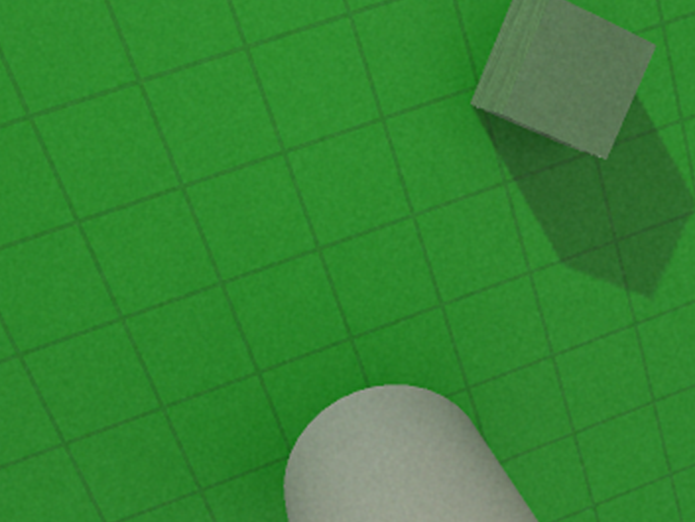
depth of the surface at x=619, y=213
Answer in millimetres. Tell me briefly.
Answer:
Somewhere near 311 millimeters.
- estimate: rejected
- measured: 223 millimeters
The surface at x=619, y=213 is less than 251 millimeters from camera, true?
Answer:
Yes
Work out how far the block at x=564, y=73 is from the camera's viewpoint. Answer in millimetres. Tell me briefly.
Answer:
That's 188 millimeters.
